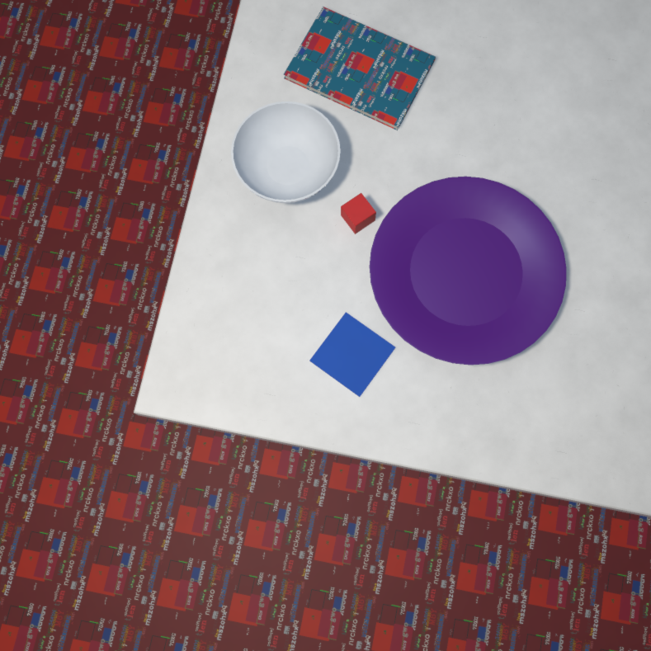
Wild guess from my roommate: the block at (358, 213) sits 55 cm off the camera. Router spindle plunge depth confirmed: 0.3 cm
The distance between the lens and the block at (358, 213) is 118.8 cm.
